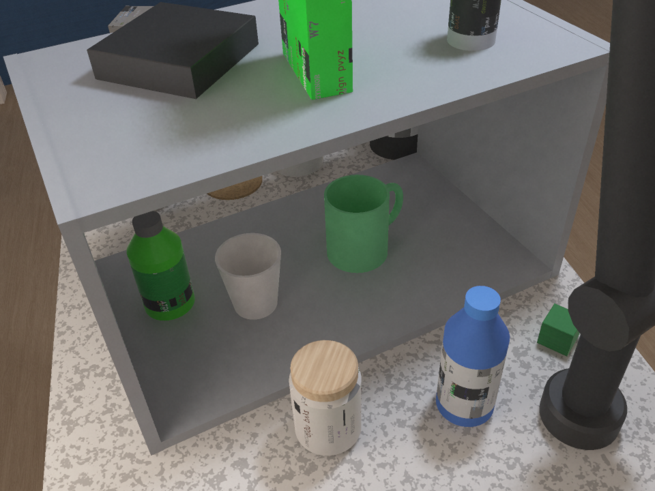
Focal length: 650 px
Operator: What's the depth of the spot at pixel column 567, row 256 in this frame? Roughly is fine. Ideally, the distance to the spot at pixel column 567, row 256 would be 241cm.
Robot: 205cm or so.
